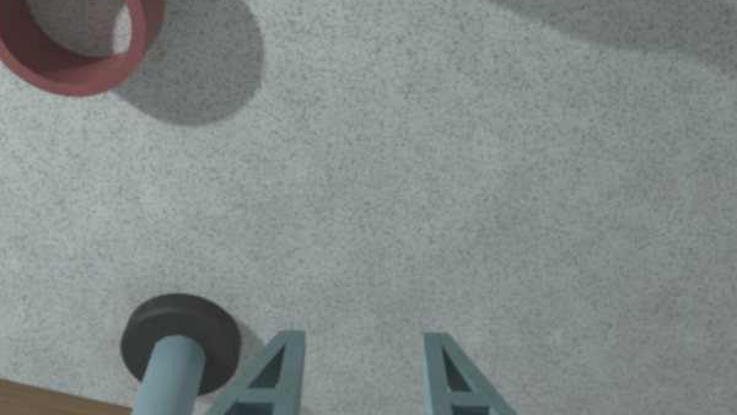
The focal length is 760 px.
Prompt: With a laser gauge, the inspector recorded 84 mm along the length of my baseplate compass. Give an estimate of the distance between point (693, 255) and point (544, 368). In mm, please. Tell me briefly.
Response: About 146 mm.

